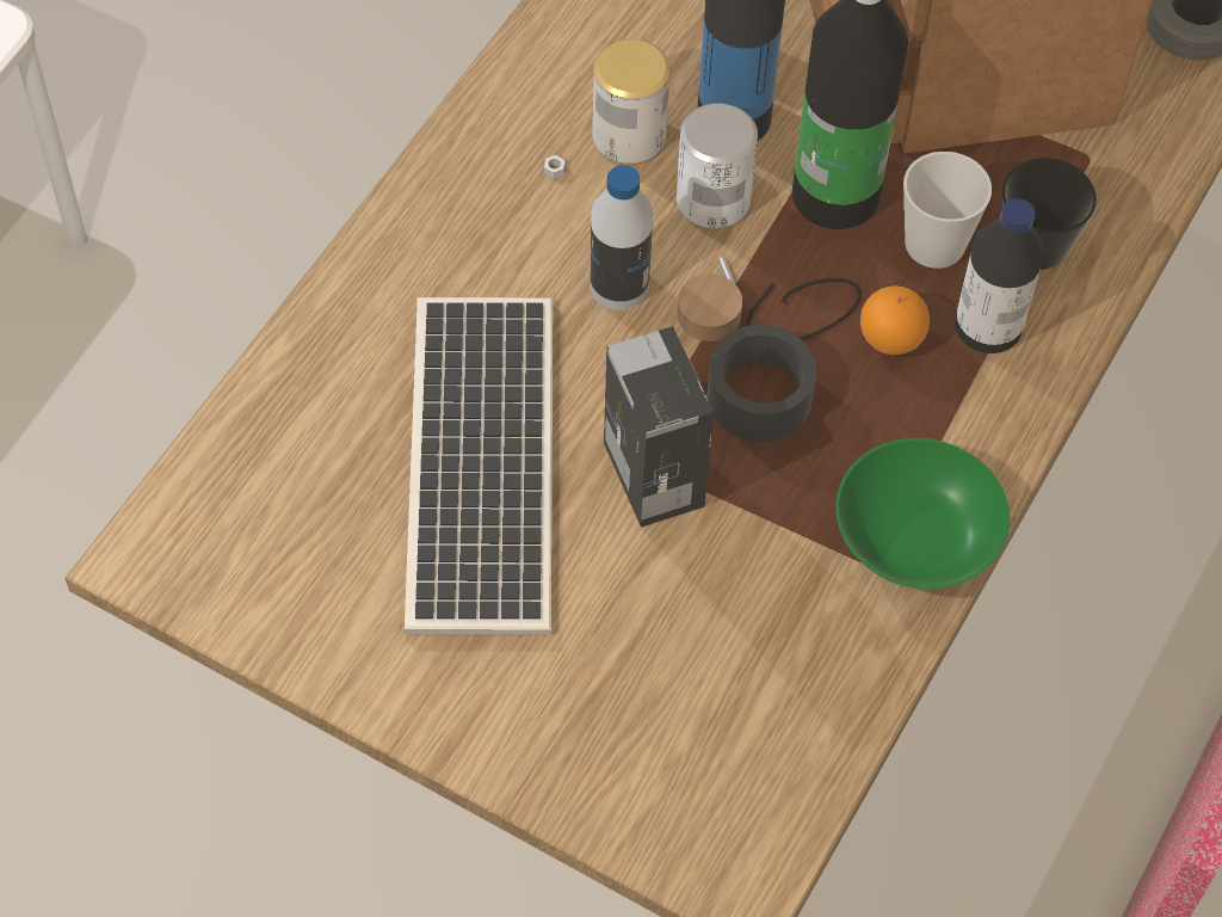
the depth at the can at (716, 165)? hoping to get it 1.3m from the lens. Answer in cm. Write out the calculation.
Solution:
Physical span ≈ 7.2 cm
Opposite edges: (678, 162), (753, 168)
Span in the image = sqrt((753 - 678)^2 + (168 - 162)^2) = 75 px
Focal length ≈ 2490 px
Distance from the camera = focal length * physical span / span in the image = 2490 * 7.2 / 75 = 239.0 cm
